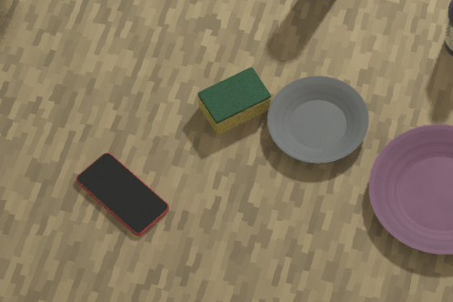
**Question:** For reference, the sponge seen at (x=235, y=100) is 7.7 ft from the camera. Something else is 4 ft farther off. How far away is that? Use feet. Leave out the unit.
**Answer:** 11.7

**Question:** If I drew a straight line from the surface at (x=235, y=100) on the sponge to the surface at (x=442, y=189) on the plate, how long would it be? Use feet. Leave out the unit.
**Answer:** 1.1

